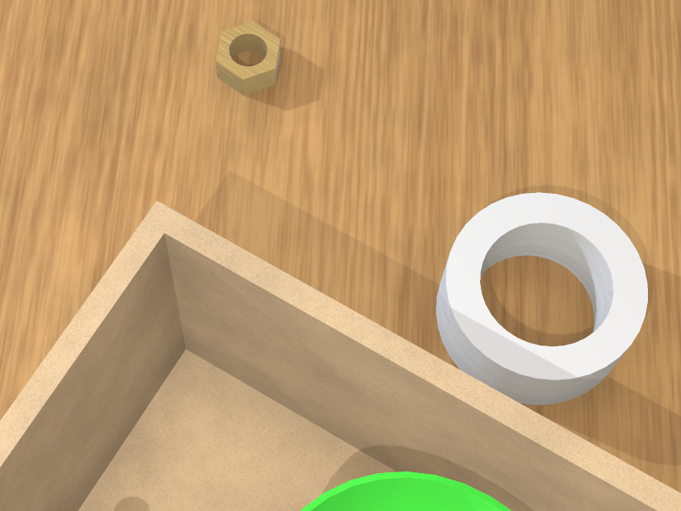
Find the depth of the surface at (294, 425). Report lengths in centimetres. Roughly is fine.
74
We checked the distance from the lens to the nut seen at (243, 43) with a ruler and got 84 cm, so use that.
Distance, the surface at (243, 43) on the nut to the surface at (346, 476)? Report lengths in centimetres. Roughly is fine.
29
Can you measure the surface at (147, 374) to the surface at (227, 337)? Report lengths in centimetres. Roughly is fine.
5
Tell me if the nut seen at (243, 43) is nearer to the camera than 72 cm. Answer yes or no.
No.
